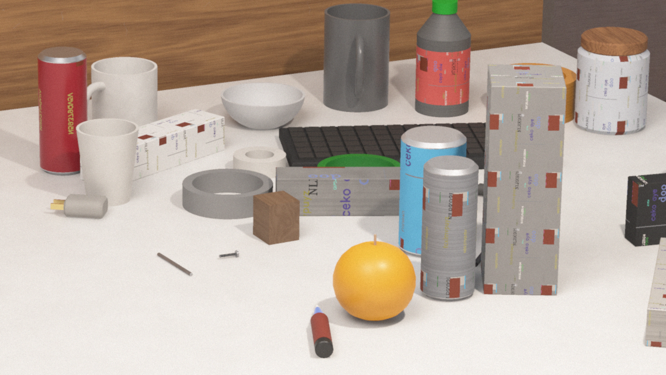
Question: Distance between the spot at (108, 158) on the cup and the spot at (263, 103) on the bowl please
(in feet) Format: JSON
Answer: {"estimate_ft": 1.2}

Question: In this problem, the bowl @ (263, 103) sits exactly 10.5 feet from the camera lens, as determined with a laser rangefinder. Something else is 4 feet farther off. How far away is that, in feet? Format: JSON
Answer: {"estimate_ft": 14.5}

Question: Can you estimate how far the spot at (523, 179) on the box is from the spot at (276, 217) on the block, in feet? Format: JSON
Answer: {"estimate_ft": 1}

